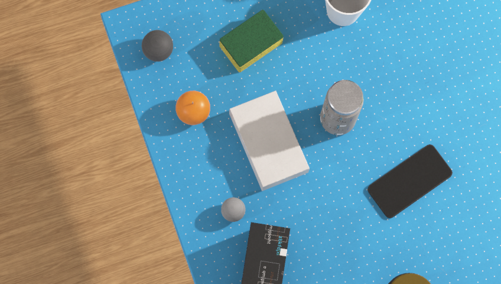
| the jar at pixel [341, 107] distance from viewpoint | 2.46 metres |
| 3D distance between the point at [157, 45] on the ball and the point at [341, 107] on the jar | 0.36 metres |
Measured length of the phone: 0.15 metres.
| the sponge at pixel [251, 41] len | 0.11 metres |
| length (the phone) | 0.15 metres |
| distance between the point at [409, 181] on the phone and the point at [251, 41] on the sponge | 0.39 metres |
